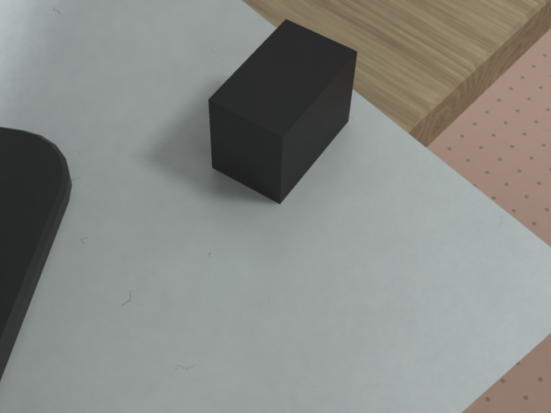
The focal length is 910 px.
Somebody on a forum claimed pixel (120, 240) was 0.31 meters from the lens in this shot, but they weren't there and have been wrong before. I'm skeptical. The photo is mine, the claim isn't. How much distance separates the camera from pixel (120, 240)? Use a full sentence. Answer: Pixel (120, 240) sits 0.325 meters from the camera.
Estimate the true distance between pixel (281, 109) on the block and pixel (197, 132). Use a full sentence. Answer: The Euclidean distance from pixel (281, 109) on the block to pixel (197, 132) measures 0.054 meters.
